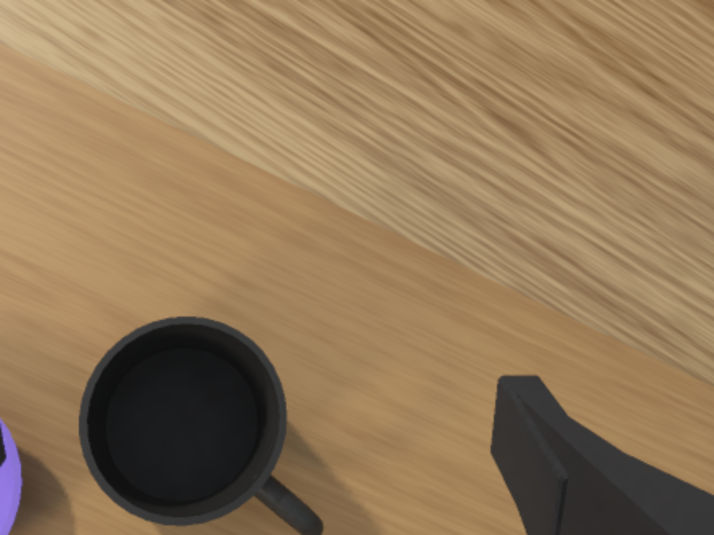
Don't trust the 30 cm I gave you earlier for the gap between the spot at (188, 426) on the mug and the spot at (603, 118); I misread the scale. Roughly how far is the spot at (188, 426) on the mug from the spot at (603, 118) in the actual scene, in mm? 318
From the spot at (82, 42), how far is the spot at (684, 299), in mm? 382
